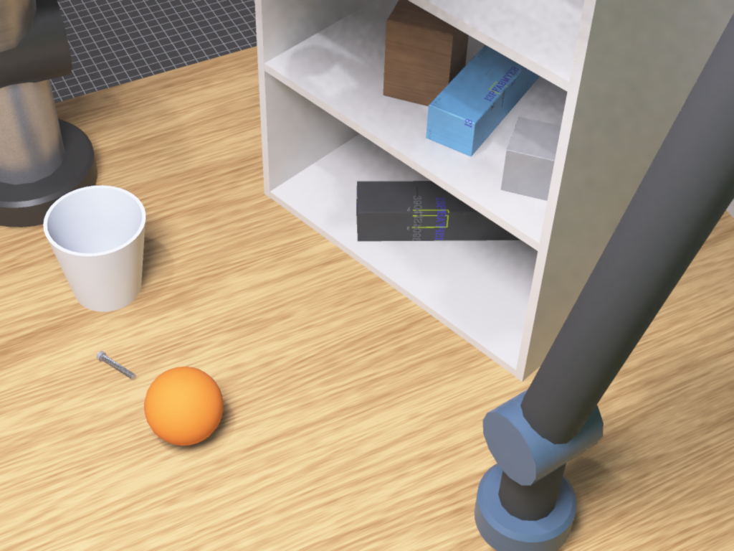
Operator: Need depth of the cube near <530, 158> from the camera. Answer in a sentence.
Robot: Relative to the camera, the cube near <530, 158> sits at a depth of 99cm.
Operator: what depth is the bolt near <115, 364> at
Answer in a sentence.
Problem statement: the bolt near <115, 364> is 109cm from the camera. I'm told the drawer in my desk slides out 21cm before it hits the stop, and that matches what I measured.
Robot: The bolt near <115, 364> sits 109cm from the camera.
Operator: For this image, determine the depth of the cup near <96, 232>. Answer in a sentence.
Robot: The camera is separated from the cup near <96, 232> by 116cm.
